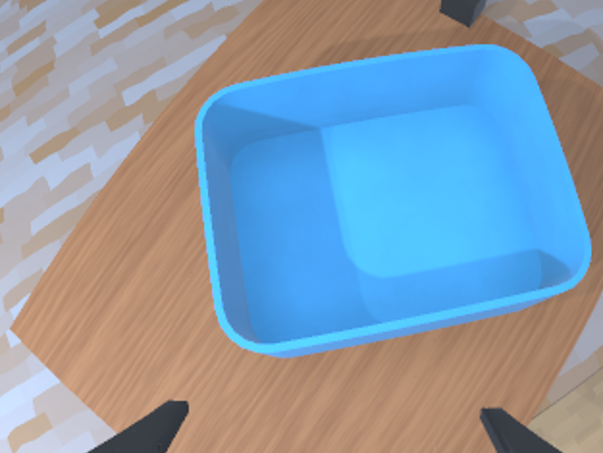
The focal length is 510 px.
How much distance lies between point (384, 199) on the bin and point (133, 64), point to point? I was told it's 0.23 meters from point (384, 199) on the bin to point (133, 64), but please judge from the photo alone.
Around 0.288 meters.

